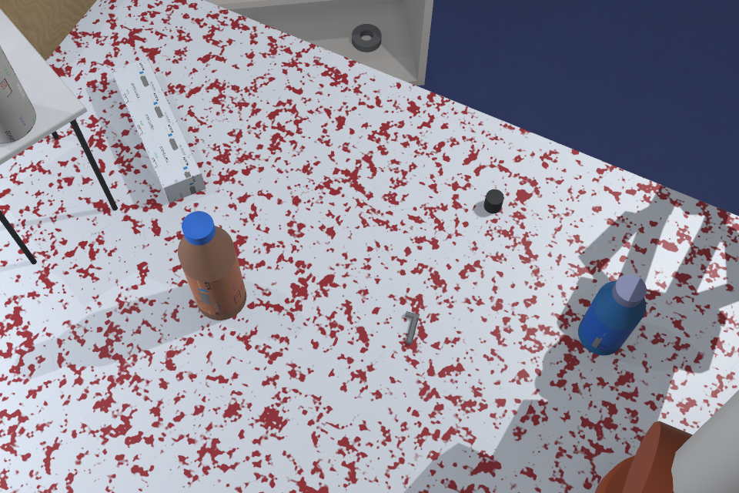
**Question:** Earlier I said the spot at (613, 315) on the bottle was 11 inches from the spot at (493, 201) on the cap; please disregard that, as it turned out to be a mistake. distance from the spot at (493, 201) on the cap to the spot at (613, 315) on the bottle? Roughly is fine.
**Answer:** 8 inches

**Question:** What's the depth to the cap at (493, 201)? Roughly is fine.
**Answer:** Approximately 40 inches.

